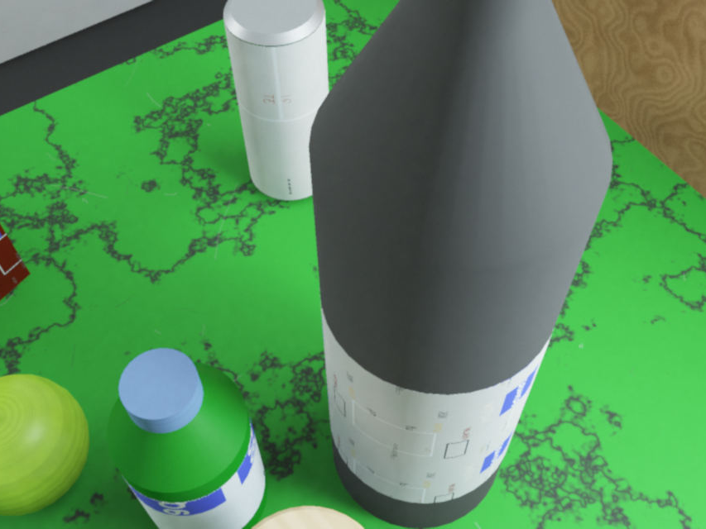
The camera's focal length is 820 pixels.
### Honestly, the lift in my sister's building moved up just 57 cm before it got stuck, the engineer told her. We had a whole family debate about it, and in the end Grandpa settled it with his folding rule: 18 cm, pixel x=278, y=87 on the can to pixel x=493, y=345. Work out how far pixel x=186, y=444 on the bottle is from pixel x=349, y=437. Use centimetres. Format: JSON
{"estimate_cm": 5.4}

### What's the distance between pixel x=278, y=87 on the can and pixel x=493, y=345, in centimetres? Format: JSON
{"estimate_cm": 18}

